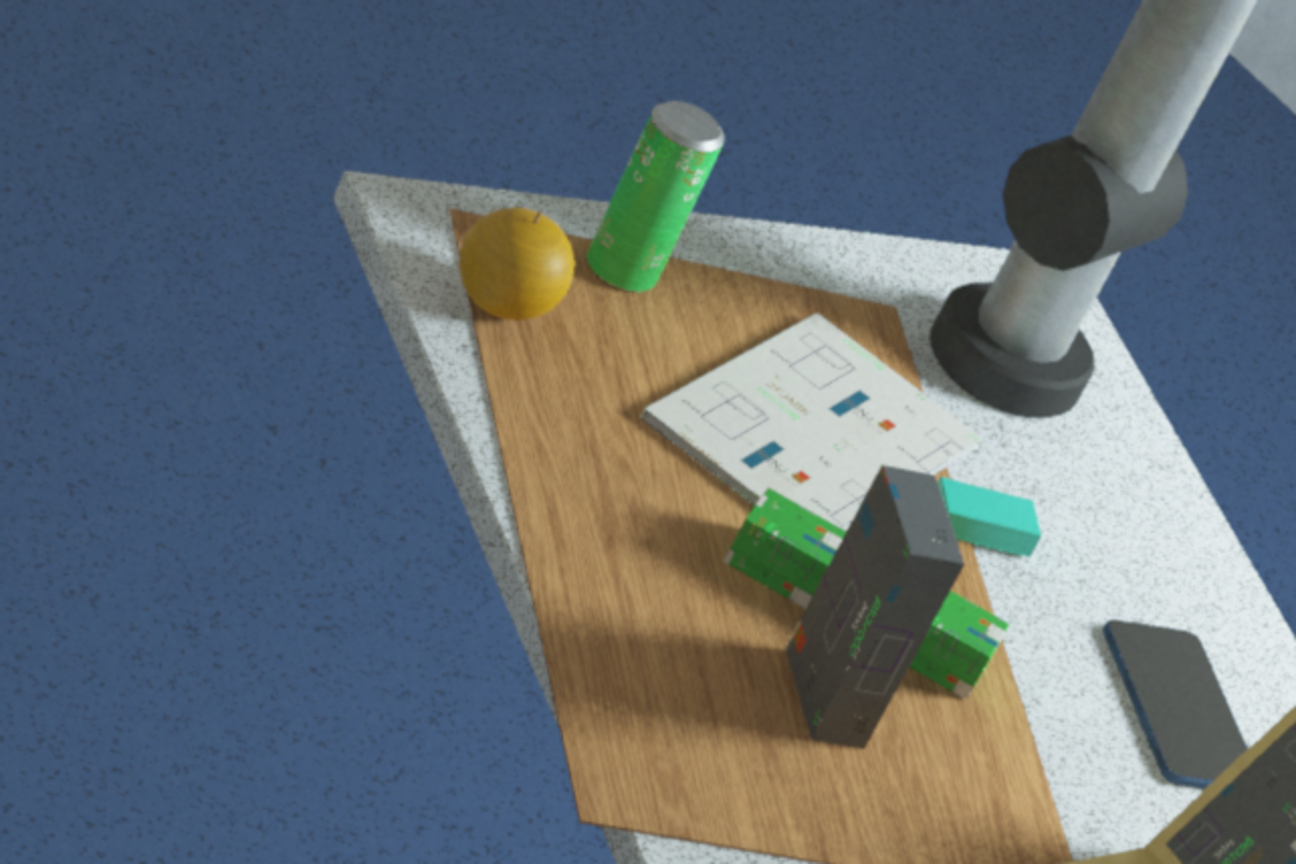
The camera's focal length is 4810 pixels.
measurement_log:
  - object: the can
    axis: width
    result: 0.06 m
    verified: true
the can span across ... 0.06 m.
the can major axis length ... 0.16 m.
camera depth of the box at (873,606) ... 3.5 m.
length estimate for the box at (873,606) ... 0.21 m.
